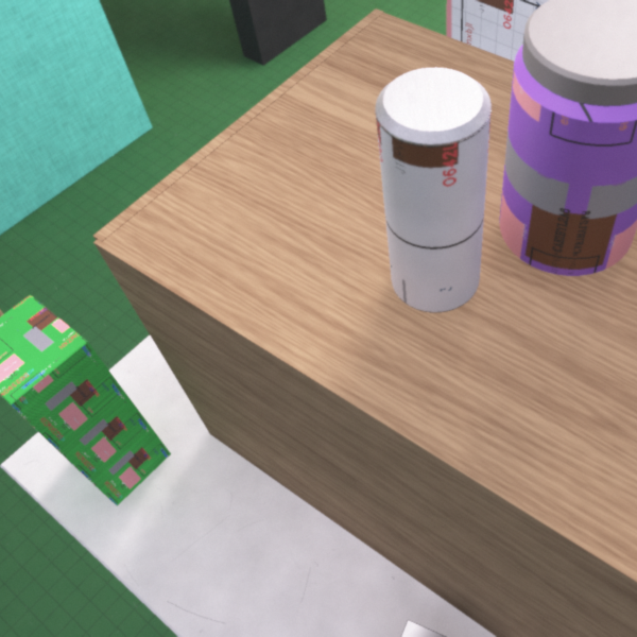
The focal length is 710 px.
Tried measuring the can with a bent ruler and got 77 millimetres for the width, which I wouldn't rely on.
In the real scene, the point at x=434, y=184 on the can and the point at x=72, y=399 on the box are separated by 358 millimetres, point to point.
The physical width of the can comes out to 50 millimetres.
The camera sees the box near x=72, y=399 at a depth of 532 millimetres.
